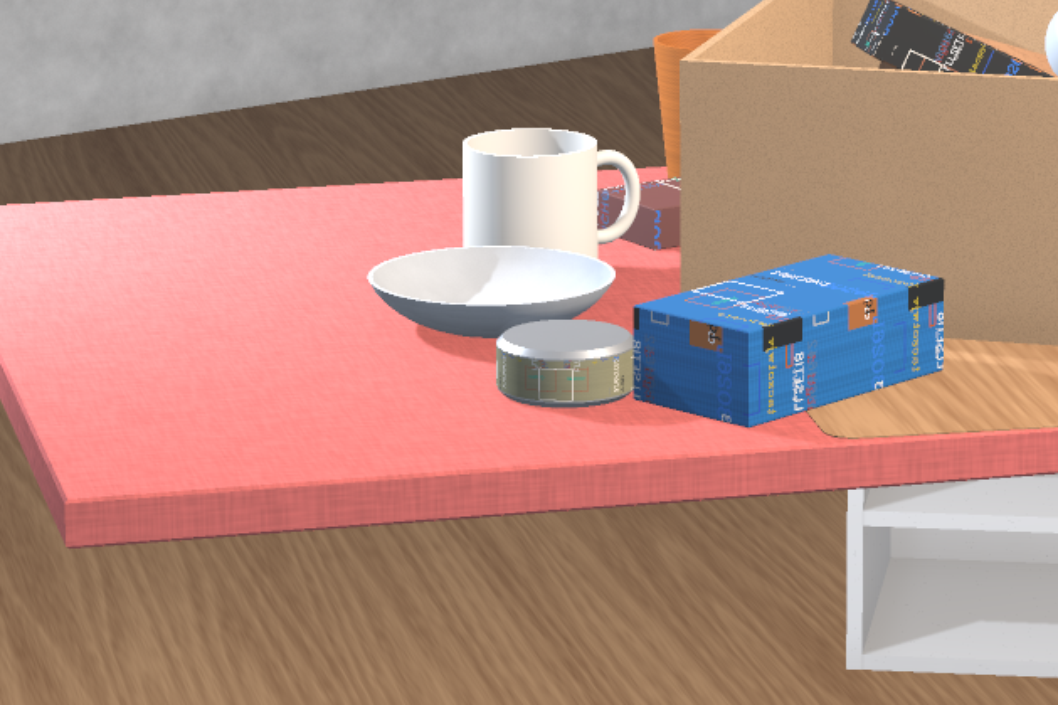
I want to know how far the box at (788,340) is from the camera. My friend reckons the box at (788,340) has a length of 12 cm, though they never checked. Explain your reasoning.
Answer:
Actual size ≈ 20.2 cm
Edges: (633, 381), (942, 300)
Apparent size = √((942 - 633)² + (381 - 300)²) = 319 px
Focal length ≈ 4670 px
Depth = focal length × actual size / apparent size = 4670 × 20.2 / 319 = 295.7 cm
